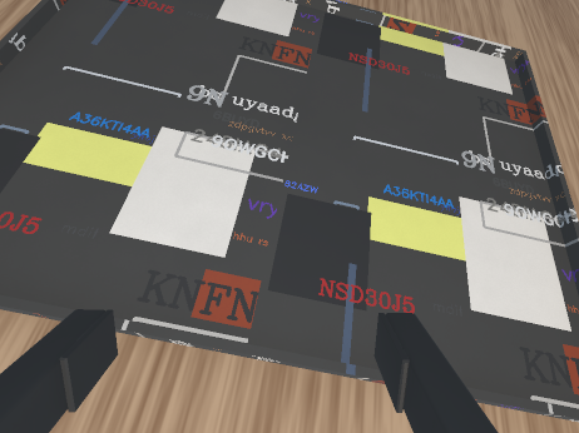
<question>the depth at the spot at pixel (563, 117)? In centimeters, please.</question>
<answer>~23.2 centimeters</answer>
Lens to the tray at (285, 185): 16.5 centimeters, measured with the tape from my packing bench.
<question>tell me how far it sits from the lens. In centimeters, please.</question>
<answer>16.5 centimeters</answer>
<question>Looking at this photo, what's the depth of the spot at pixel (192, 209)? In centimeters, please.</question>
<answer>~15.1 centimeters</answer>
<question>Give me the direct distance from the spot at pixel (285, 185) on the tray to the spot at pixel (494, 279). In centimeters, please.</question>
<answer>~11 centimeters</answer>
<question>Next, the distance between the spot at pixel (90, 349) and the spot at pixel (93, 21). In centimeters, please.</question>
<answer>~20 centimeters</answer>
